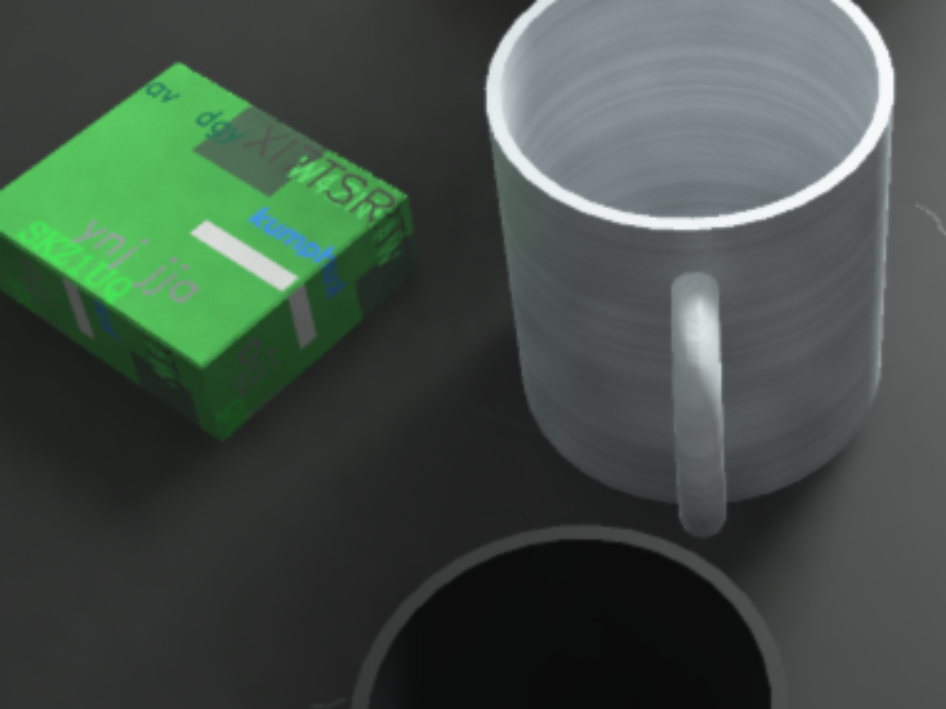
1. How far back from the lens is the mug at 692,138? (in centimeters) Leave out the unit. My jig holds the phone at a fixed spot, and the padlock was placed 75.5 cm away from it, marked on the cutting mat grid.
54.3
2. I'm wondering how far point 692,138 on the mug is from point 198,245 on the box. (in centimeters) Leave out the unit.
12.6
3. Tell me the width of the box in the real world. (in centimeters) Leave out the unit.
9
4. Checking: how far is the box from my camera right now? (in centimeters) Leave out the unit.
52.9
